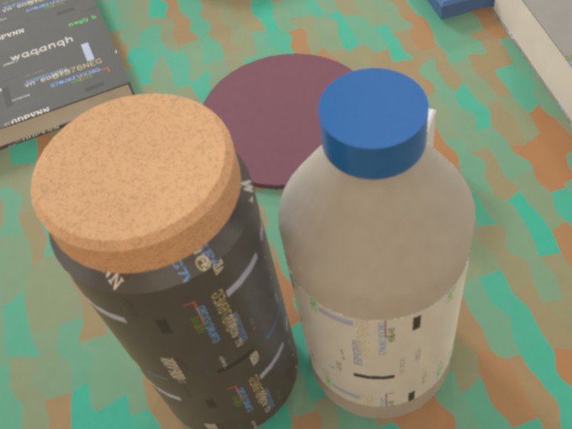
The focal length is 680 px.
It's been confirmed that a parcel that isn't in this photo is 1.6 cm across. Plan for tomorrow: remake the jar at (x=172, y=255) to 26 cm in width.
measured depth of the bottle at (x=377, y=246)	19.8 cm
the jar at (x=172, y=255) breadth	5.5 cm
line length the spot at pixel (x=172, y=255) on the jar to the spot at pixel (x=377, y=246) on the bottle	5.8 cm
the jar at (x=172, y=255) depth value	18 cm
